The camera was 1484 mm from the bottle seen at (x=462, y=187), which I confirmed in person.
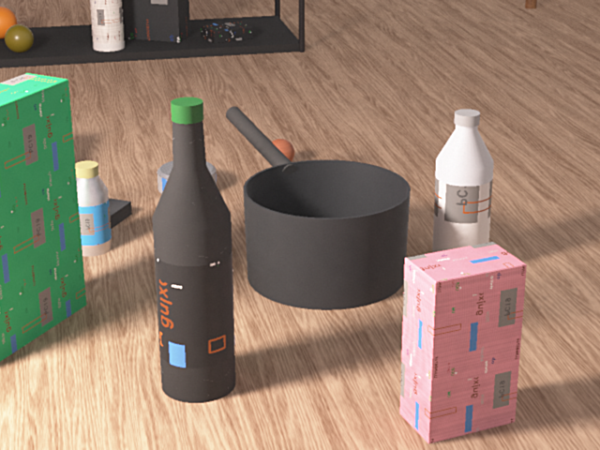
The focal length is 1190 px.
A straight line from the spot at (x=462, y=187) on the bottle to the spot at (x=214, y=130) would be 716 mm long.
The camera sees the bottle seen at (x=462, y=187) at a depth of 1484 mm.
